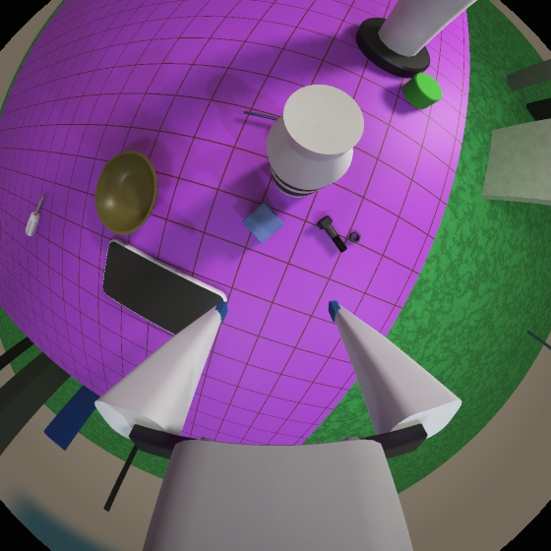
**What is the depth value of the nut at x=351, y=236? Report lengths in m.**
0.198

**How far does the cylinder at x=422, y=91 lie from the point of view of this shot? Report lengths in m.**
0.127

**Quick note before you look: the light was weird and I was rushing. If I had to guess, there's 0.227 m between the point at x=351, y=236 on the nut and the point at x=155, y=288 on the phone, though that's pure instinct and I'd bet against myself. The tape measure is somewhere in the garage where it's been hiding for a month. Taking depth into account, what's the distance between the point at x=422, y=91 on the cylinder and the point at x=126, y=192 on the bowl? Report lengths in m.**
0.323

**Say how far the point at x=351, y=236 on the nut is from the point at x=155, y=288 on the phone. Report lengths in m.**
0.208

